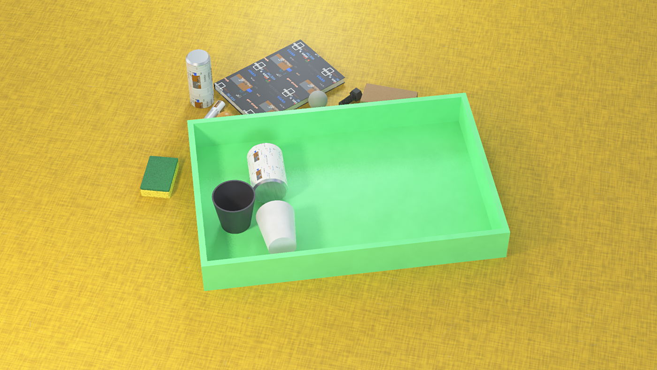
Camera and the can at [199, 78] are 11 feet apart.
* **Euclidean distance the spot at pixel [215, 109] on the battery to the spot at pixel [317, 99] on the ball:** 1 foot
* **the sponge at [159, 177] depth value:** 11 feet
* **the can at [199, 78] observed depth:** 11 feet
